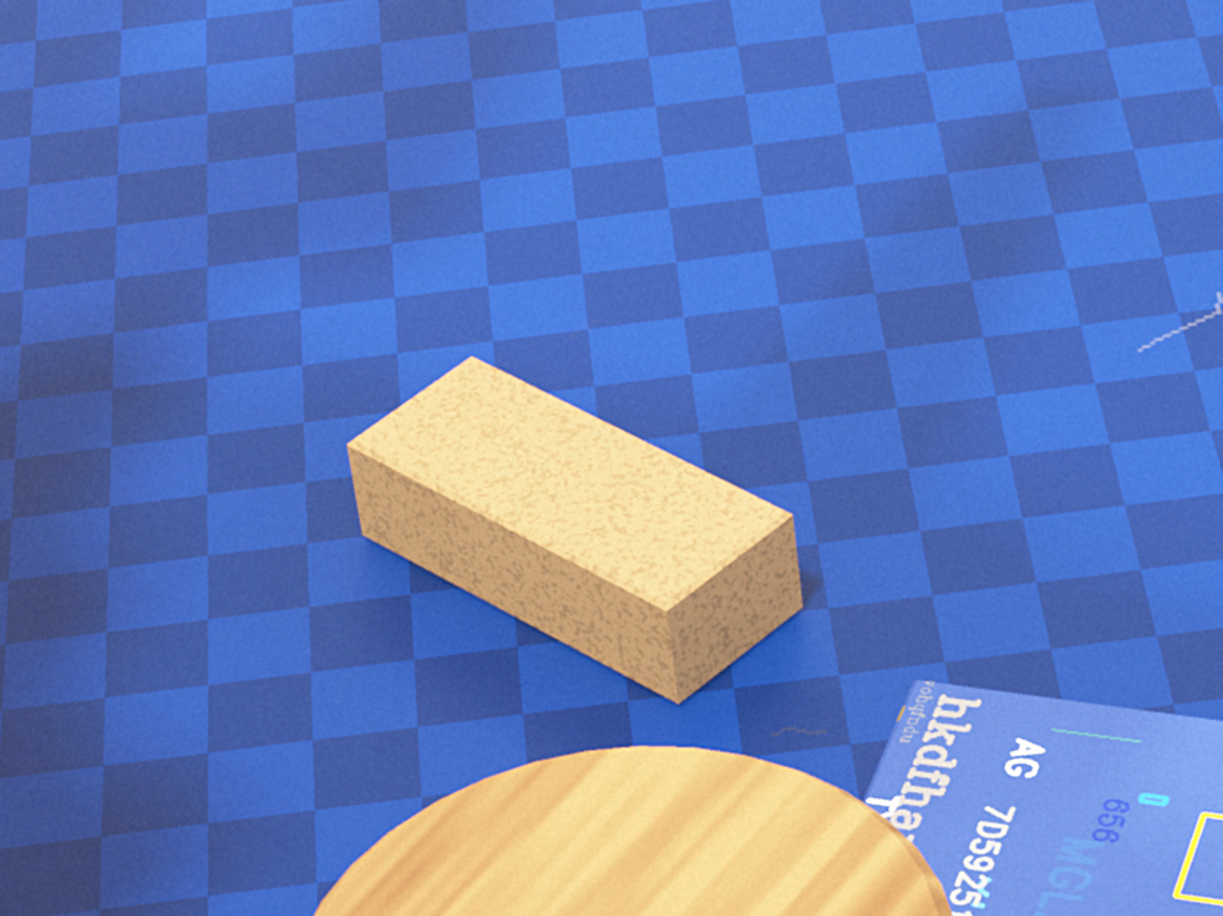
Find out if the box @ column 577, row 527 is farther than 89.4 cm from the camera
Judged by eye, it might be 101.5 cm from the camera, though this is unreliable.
No

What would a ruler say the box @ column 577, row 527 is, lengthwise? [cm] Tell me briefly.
The overall length of the box @ column 577, row 527 works out to 7.6 cm.

